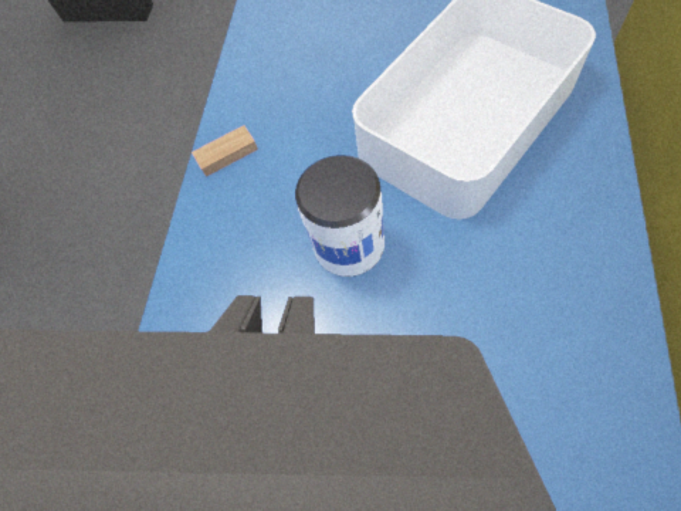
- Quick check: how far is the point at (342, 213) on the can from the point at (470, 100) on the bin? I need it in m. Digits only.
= 0.275
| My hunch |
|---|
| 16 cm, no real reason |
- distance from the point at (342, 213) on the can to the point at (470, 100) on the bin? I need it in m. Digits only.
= 0.275
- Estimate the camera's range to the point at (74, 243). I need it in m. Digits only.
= 1.459
